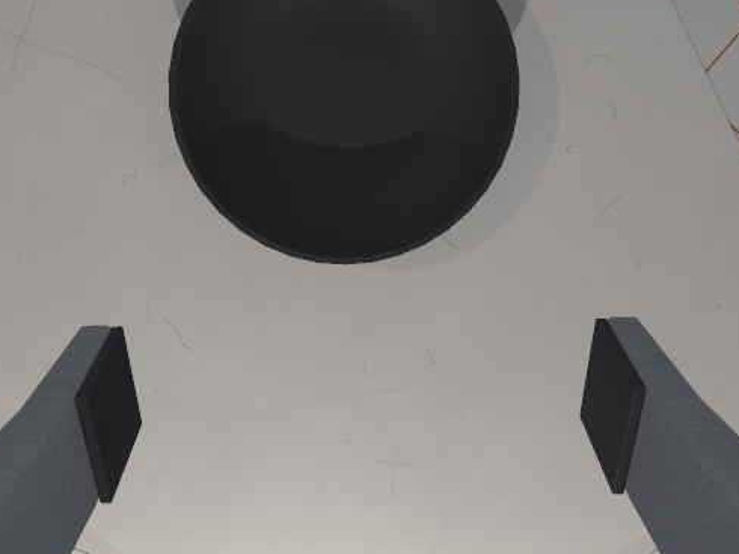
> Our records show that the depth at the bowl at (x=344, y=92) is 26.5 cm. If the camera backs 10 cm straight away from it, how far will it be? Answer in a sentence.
That comes to 36.5 cm.
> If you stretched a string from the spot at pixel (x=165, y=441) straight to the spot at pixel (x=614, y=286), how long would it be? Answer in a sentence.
Taking depth into account, the spot at pixel (x=165, y=441) and the spot at pixel (x=614, y=286) are 20.9 cm apart.
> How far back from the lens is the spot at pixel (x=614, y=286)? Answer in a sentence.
The depth of the spot at pixel (x=614, y=286) is 31.3 cm.
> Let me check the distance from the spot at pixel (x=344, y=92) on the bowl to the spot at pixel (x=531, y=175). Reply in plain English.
Straight-line distance, the spot at pixel (x=344, y=92) on the bowl to the spot at pixel (x=531, y=175): 7.9 cm.
